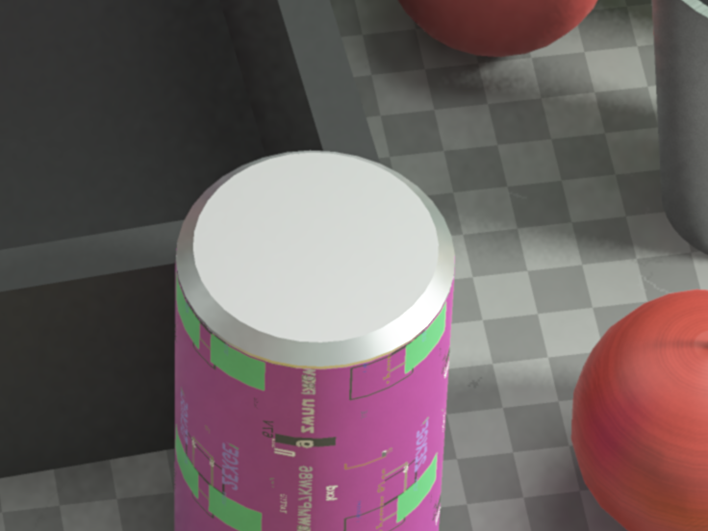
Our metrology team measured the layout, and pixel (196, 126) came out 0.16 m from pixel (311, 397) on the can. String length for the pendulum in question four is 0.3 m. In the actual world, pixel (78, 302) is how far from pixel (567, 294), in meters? 0.12 m.
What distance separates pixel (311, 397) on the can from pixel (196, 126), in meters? 0.16 m.
